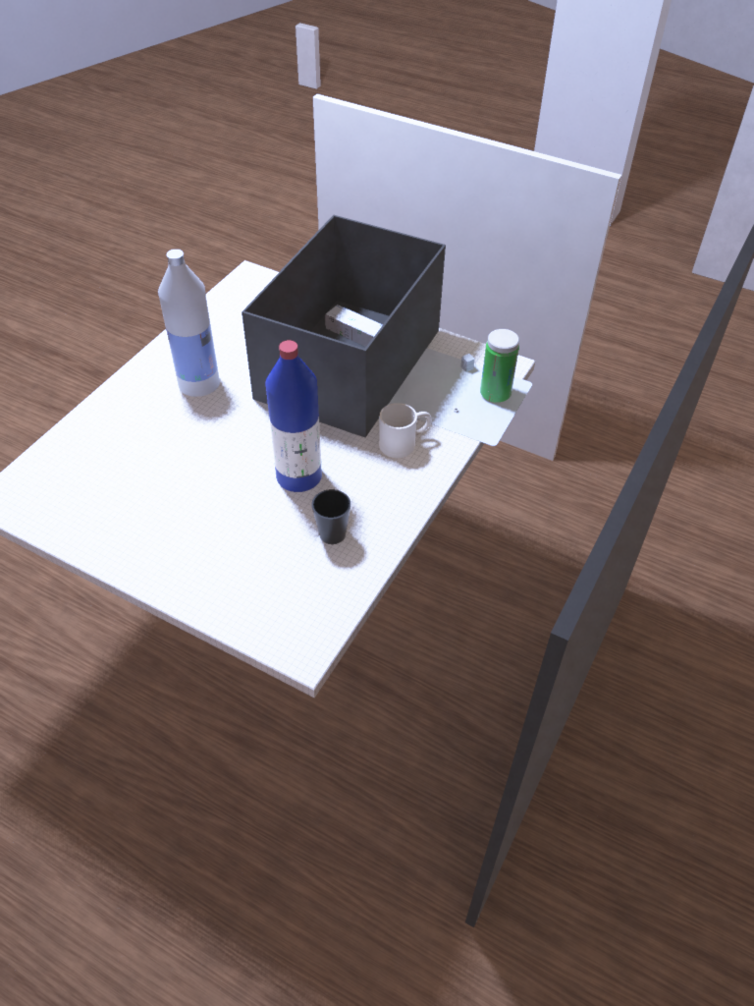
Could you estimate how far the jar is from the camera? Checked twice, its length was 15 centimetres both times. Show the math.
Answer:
Real size = 15.0 cm (given)
Endpoints: (493, 401), (505, 329)
Apparent size = √((505 - 493)² + (401 - 329)²) = 73 px
Focal length ≈ 870 px
Depth = focal length × real size / apparent size = 870 × 15.0 / 73 = 178.8 cm
